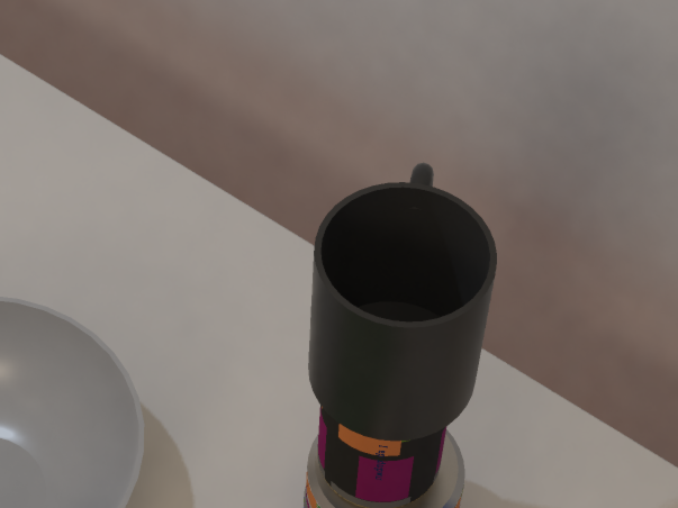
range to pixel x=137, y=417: 38.6 inches.
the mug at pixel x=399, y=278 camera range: 33.8 inches.
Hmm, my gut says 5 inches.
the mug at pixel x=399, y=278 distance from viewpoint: 33.8 inches.
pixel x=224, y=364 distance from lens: 42.6 inches.
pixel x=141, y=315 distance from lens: 43.4 inches.
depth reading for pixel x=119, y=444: 39.5 inches.
